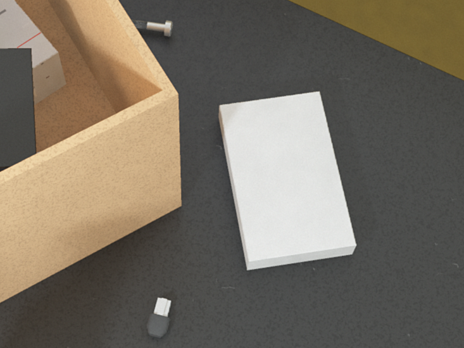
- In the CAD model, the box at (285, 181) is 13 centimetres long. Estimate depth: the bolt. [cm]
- about 78.9 centimetres
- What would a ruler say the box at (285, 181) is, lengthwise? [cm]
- 13 centimetres
